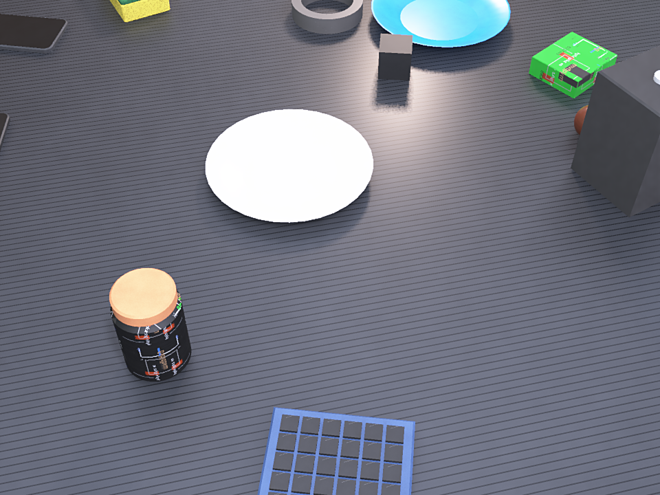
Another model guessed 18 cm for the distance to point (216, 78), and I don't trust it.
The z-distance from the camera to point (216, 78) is 114.1 cm.
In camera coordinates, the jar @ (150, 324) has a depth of 75 cm.
